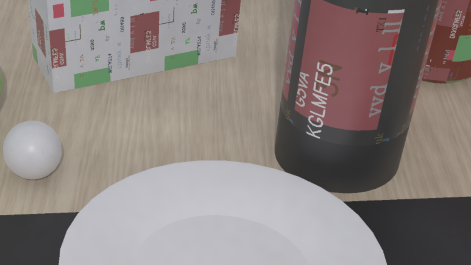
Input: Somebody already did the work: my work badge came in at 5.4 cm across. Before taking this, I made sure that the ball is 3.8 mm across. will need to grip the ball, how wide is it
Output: About 3.8 cm, going by the photo. Is 3.8 mm a typo?
